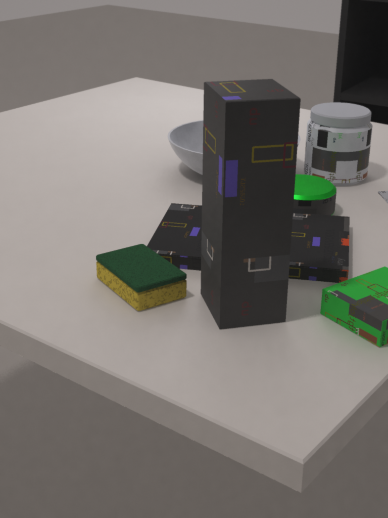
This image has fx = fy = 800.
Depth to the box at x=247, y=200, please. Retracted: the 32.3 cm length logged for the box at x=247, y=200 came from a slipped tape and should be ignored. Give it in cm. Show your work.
Physical span ≈ 22.3 cm
Endpoints: (248, 325), (252, 80)
Span in the image = √((252 - 248)² + (325 - 80)²) = 245 px
Depth = focal length × physical span / span in the image = 800 × 22.3 / 245 = 72.8 cm
